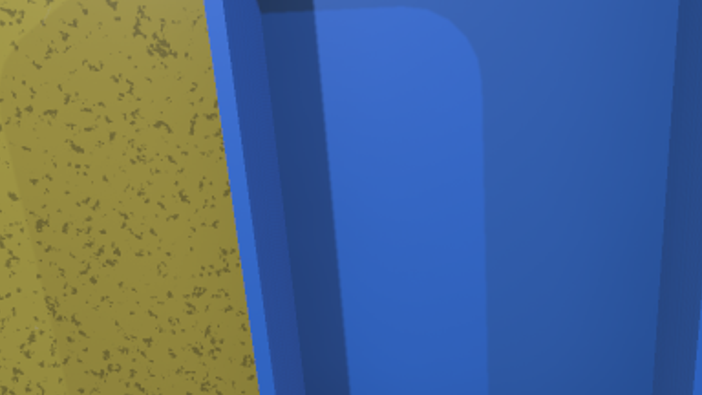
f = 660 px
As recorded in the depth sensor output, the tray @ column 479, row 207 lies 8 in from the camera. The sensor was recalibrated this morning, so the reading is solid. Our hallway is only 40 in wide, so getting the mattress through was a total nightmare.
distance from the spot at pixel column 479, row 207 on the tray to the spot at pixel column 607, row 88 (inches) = 2
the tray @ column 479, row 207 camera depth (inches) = 8
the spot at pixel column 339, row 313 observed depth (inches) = 9
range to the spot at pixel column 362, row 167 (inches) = 8
